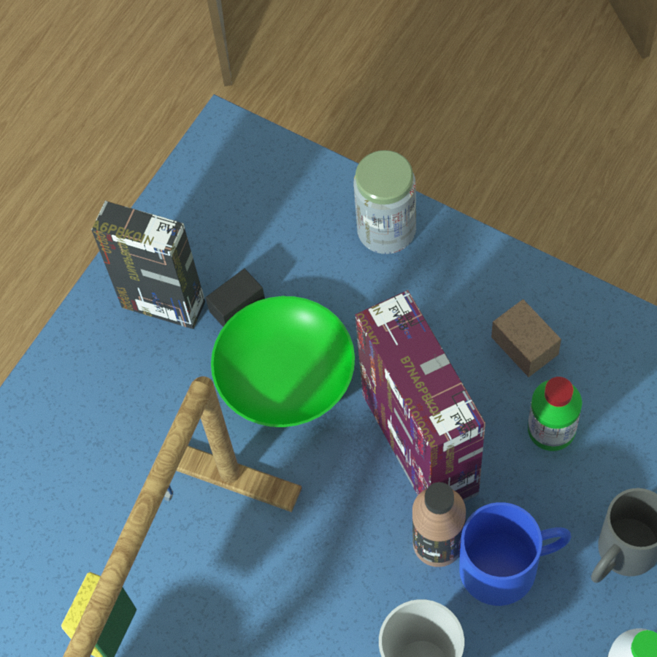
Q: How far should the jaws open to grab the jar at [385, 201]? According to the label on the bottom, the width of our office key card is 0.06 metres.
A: 0.07 metres
